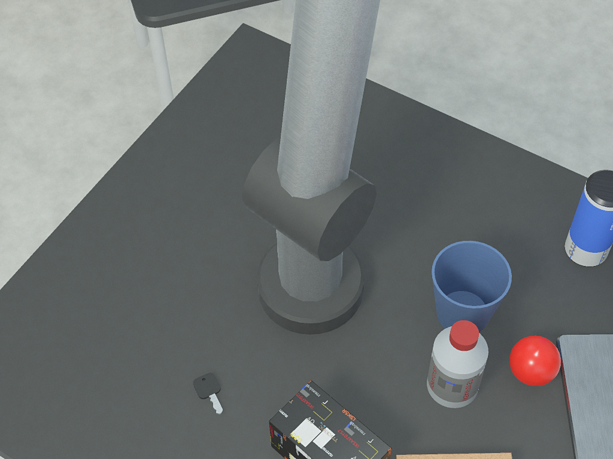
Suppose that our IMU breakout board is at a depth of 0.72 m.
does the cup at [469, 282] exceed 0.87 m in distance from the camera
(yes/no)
Yes.
